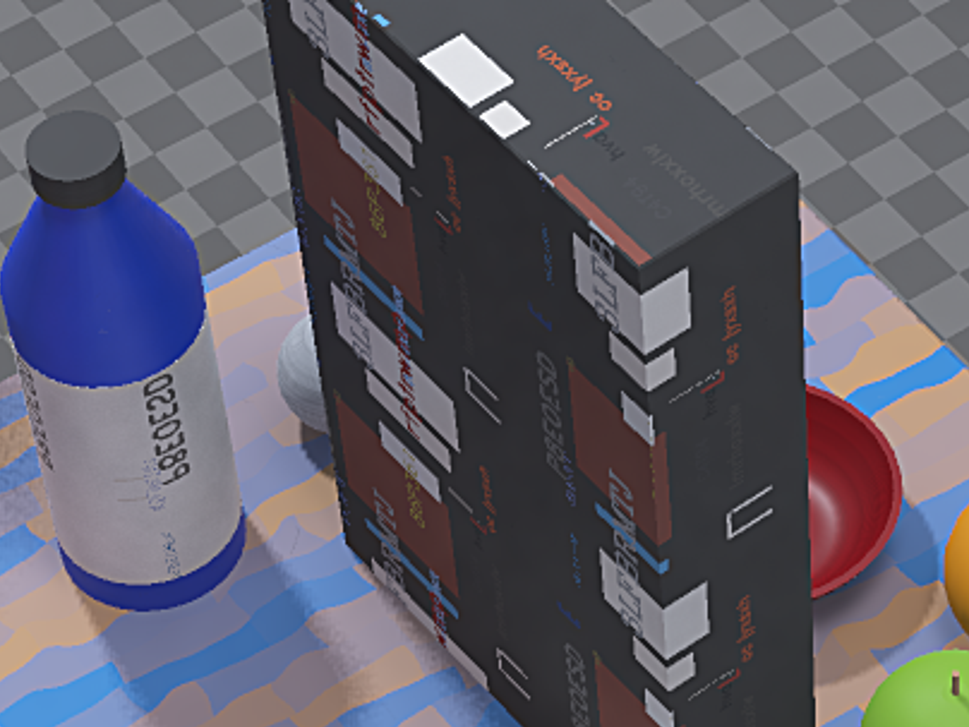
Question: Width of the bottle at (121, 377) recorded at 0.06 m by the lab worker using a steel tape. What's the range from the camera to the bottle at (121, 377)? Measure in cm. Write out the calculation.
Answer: Real span ≈ 6.0 cm (as stated)
Edge pixels: (21, 378), (212, 342)
Span in pixels = √((212 - 21)² + (378 - 342)²) = 194 px
Focal length ≈ 4710 px
Distance = focal length × real span / span in pixels = 4710 × 6.0 / 194 = 145.7 cm
